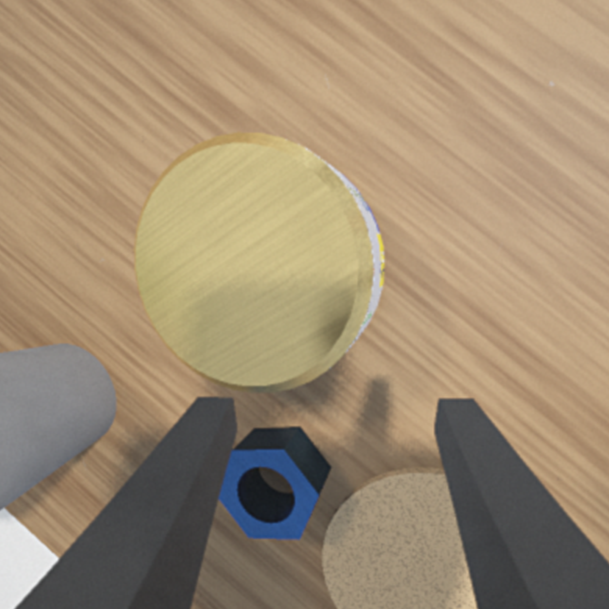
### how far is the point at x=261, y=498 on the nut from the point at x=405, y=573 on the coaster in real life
6.8 centimetres

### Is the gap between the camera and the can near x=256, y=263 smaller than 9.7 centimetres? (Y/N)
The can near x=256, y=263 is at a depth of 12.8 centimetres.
N

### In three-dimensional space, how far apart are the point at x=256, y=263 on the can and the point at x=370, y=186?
5.3 centimetres

